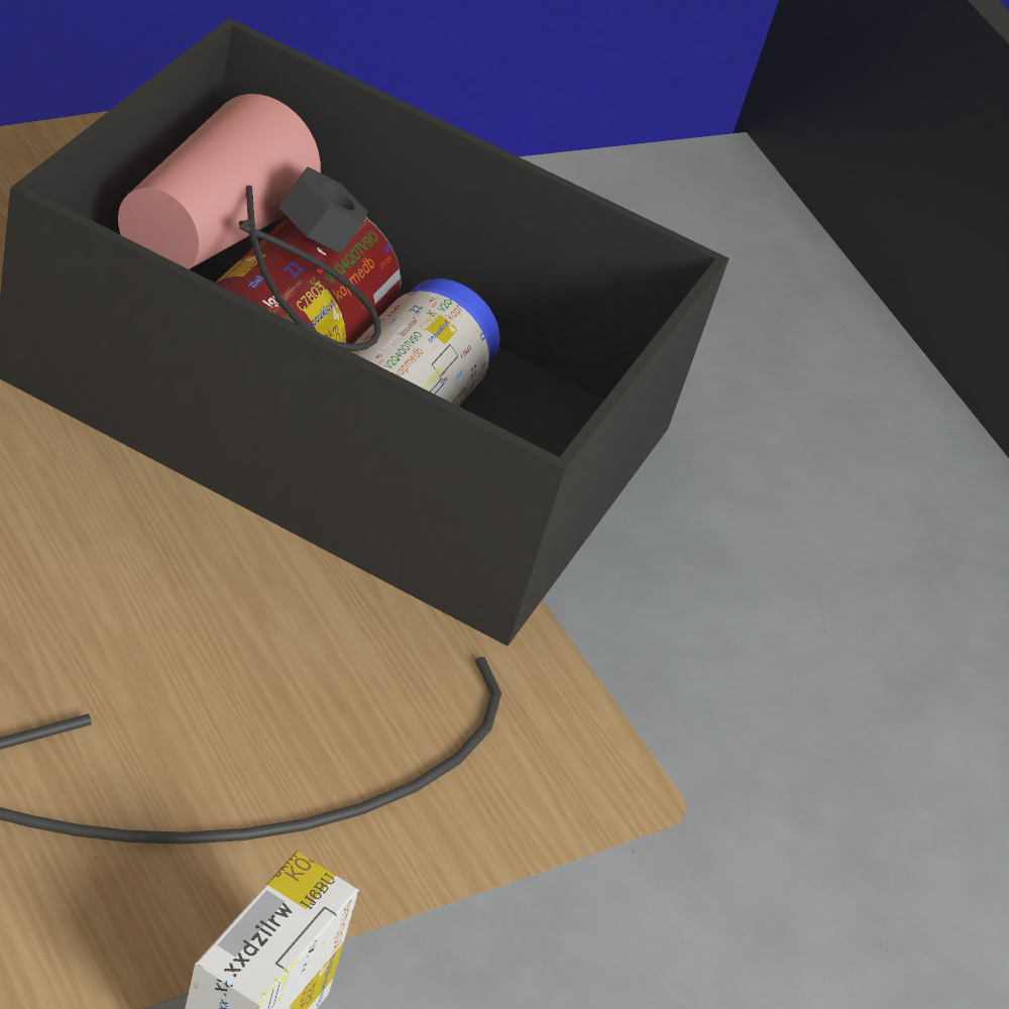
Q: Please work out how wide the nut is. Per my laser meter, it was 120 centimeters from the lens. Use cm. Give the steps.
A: Distance = 120.0 cm (given)
Endpoints: (292, 186), (355, 234)
Span in the image = sqrt((355 - 292)^2 + (234 - 186)^2) = 79 px
Focal length: about 2390 px
Physical span = distance * span in the image / focal length = 120.0 * 79 / 2390 = 4.0 cm
